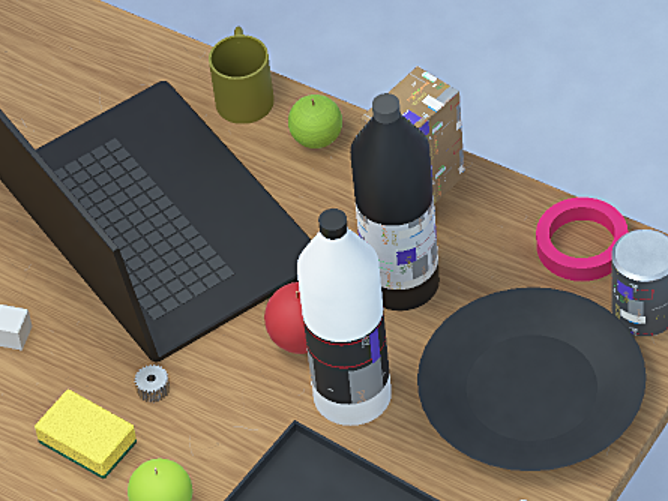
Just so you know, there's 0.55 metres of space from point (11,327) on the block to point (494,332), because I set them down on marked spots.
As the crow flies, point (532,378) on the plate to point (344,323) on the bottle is 0.27 metres.
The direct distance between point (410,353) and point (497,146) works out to 1.22 metres.
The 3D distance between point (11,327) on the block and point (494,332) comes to 0.55 metres.
